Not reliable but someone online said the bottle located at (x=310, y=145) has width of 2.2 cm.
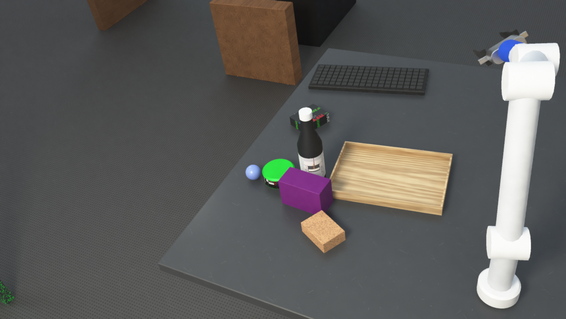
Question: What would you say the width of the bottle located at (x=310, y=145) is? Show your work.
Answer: Distance from the camera ≈ 125.4 cm
Endpoints: (297, 144), (321, 141)
Size in pixels = √((321 − 297)² + (144 − 141)²) = 24 px
Focal length ≈ 530 px
Physical size = distance from the camera × size in pixels ÷ focal length = 125.4 × 24 ÷ 530 = 5.7 cm
